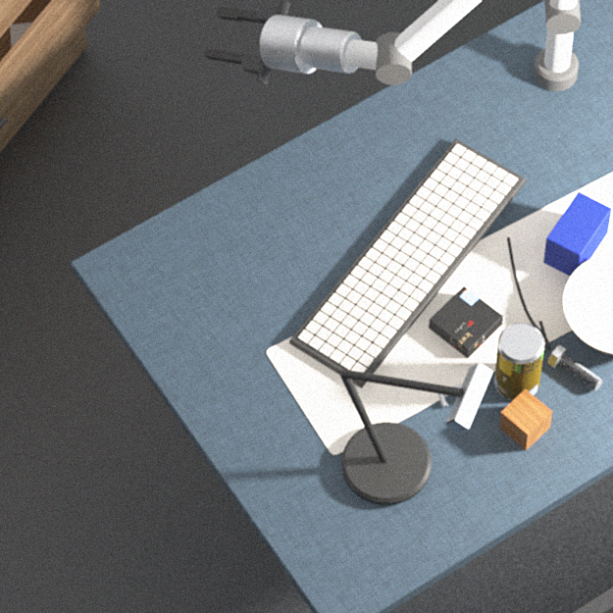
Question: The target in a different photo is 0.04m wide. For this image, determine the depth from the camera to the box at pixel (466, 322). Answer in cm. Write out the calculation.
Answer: Actual size: about 8.4 cm
Edge pixels: (446, 341), (485, 302)
Size in the image = sqrt((485 - 446)^2 + (341 - 302)^2) = 55 px
Focal length: about 2190 px
Depth = focal length * actual size / size in the image = 2190 * 8.4 / 55 = 334.5 cm
